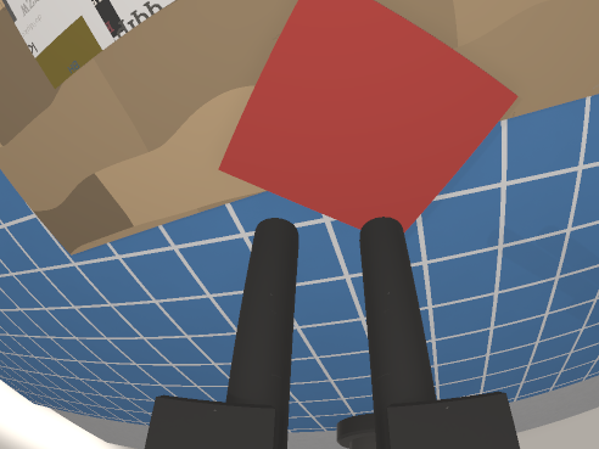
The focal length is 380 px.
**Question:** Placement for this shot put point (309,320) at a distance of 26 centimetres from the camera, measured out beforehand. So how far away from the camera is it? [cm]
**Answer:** 26 centimeters.

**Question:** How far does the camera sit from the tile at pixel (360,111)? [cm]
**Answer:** 15 centimeters.

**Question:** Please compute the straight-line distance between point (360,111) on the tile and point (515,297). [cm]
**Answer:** 18.1 centimeters.

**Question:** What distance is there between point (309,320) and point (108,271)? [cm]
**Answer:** 14.6 centimeters.

